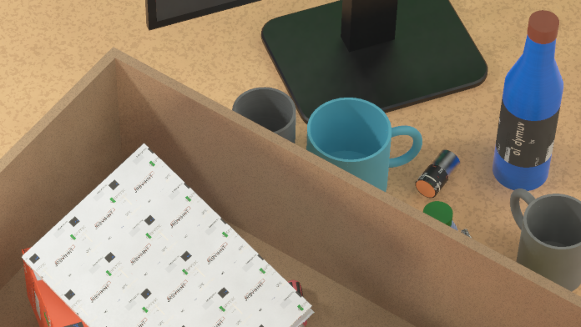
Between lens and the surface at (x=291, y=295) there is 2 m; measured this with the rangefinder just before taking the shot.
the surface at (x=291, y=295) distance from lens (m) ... 2
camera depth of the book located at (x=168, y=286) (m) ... 2
